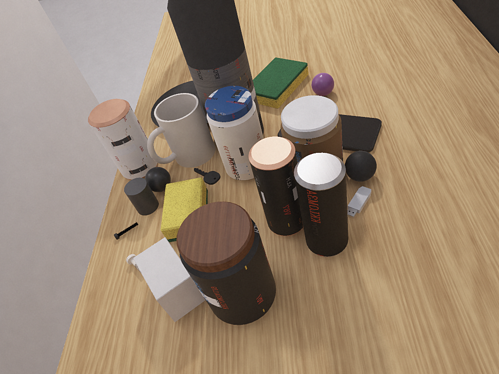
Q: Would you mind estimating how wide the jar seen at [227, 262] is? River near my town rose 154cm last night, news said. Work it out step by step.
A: Distance ≈ 38.4 cm
Edge pixels: (190, 276), (264, 251)
Size in pixels = √((264 − 190)² + (276 − 251)²) = 78 px
Focal length ≈ 390 px
Actual size = distance × size in pixels ÷ focal length = 38.4 × 78 ÷ 390 = 7.7 cm
